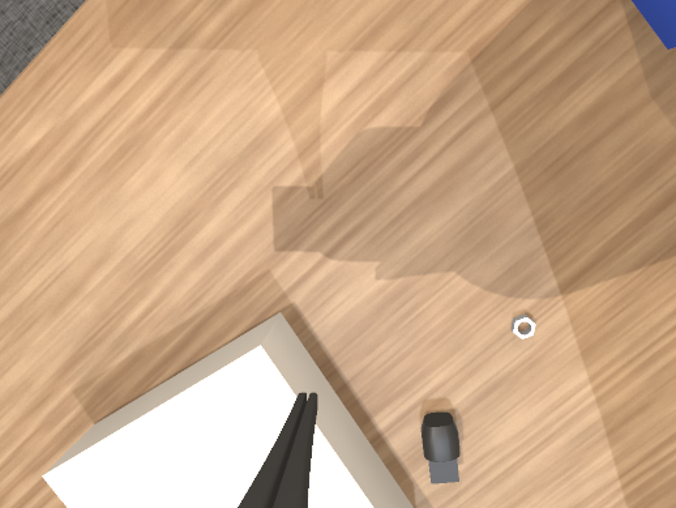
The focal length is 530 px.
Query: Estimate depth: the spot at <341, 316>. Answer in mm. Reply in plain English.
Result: The distance from the camera to the spot at <341, 316> is 254 mm.
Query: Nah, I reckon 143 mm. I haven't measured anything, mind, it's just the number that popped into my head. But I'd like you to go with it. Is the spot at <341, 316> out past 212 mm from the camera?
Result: yes
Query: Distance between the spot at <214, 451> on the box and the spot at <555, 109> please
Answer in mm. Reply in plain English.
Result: The straight-line distance between the spot at <214, 451> on the box and the spot at <555, 109> is 207 mm.
